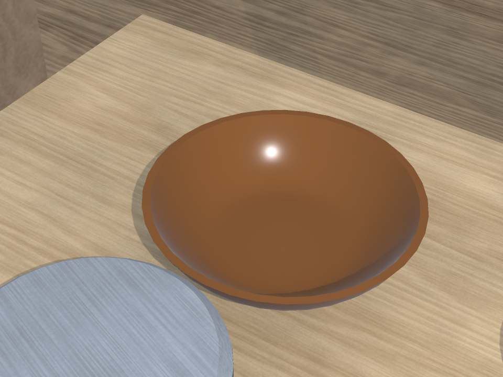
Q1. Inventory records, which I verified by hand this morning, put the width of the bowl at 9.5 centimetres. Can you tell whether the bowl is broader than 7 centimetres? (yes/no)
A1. yes

